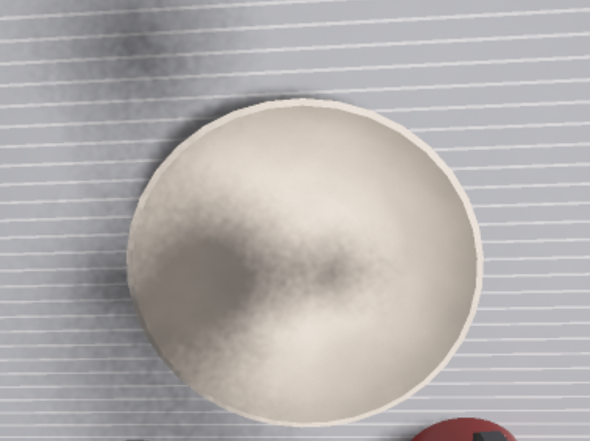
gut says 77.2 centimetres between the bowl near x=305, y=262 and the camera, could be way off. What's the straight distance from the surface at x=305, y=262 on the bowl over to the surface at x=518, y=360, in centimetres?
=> 14.8
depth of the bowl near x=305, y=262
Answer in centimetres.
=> 29.1
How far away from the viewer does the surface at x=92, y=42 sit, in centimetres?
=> 26.5
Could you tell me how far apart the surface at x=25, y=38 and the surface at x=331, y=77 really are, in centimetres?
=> 15.8
